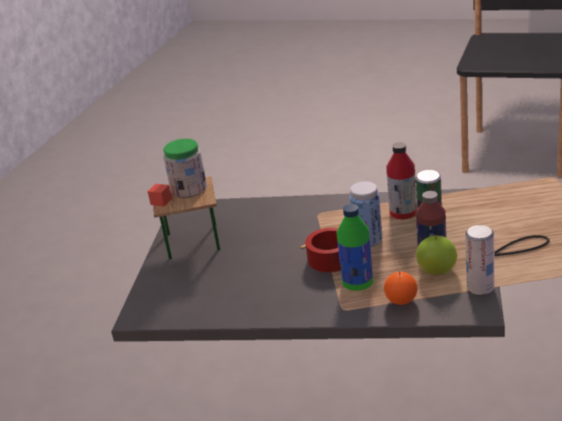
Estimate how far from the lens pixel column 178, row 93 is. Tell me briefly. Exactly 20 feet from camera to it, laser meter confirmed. The stated value is 20 feet.
